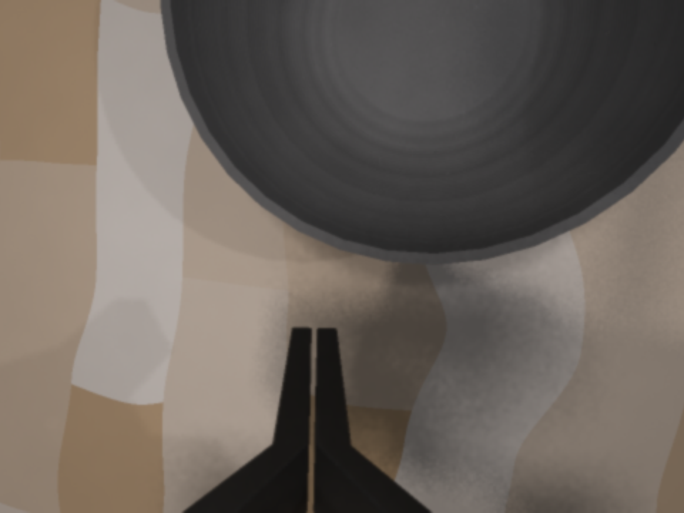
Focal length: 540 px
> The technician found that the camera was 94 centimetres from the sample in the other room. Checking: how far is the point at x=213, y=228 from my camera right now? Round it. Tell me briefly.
Roughly 20 centimetres.
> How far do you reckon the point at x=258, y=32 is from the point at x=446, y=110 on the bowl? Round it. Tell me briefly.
Approximately 7 centimetres.
